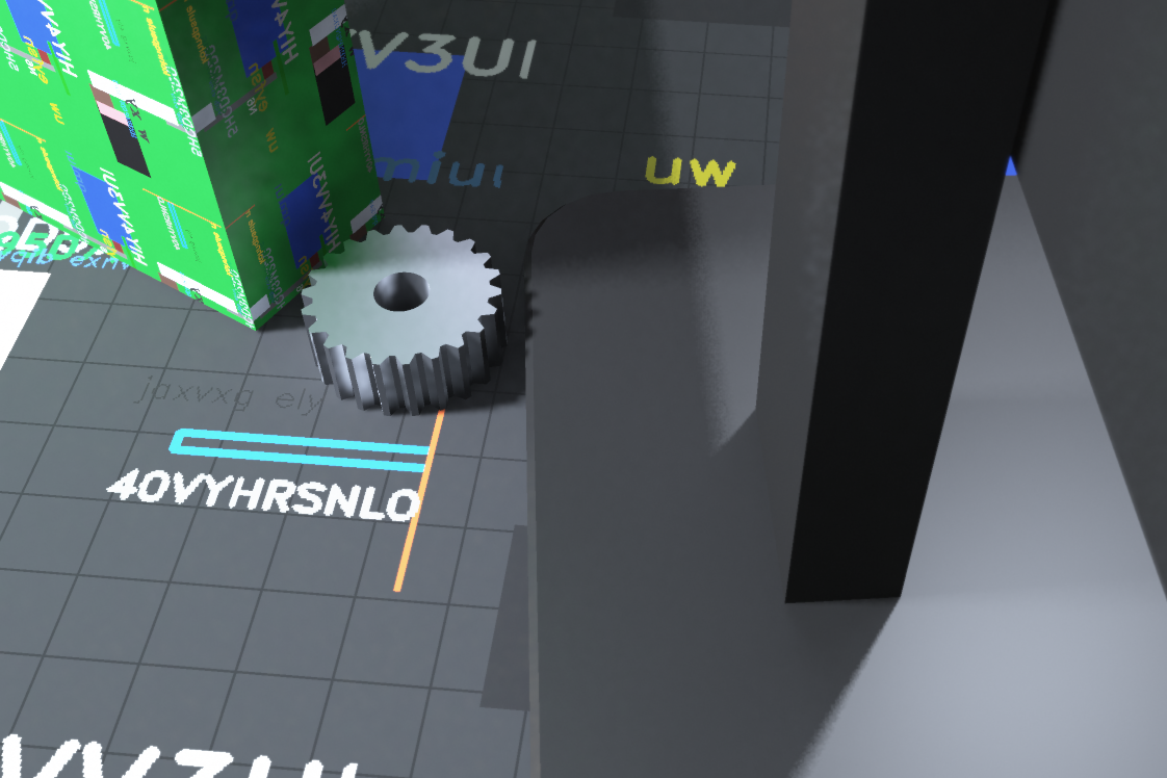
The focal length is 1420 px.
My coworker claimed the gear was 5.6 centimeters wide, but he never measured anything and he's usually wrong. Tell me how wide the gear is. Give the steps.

Depth: about 34.5 cm
Opposite edges: (308, 338), (503, 302)
Span in pixels = sqrt((503 - 308)^2 + (338 - 302)^2) = 198 px
True span = depth * span in pixels / focal length = 34.5 * 198 / 1420 = 4.8 cm
